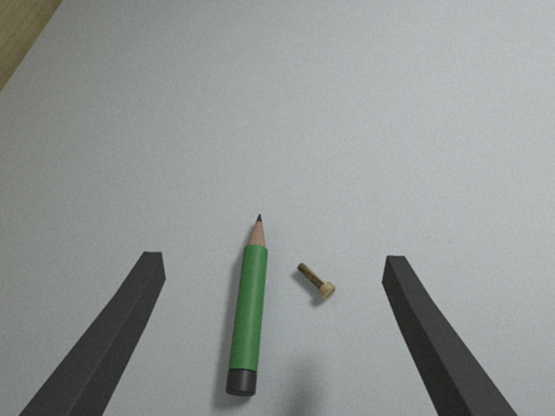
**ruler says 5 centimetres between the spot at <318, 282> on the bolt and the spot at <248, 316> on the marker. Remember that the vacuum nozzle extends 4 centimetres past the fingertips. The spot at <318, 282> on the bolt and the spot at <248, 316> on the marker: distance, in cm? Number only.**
5

